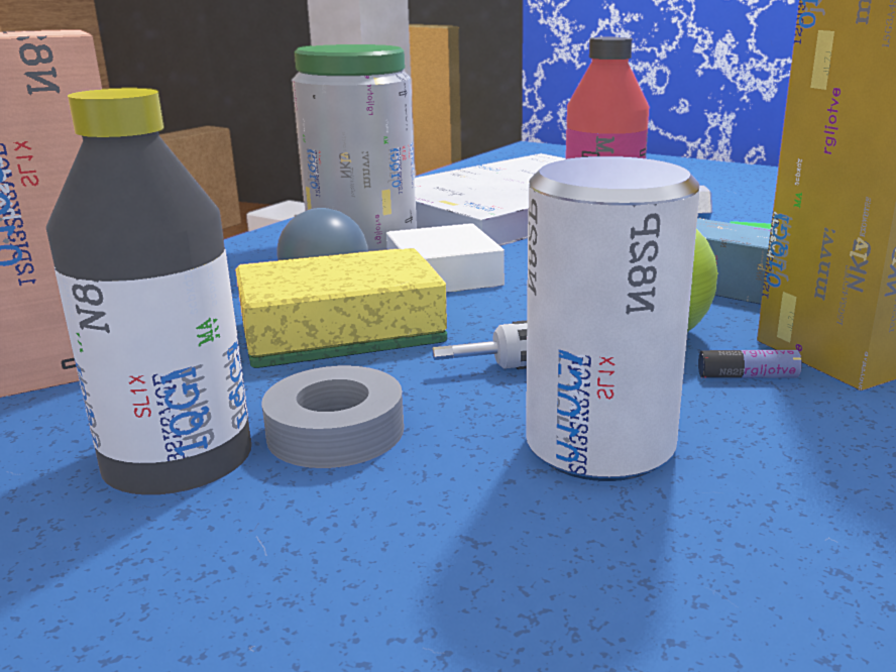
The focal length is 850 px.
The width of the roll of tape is 5.9 cm.
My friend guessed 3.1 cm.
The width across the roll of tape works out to 5.9 cm.
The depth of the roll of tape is 35.1 cm.
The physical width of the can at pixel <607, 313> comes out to 6.4 cm.
